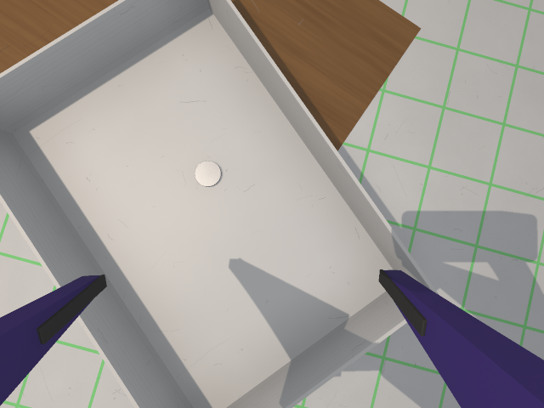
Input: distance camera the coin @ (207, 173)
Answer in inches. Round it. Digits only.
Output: 7
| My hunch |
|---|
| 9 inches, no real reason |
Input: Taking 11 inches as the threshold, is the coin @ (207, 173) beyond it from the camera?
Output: No.
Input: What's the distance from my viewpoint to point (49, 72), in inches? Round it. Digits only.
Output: 6
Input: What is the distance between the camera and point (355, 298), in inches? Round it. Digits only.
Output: 7
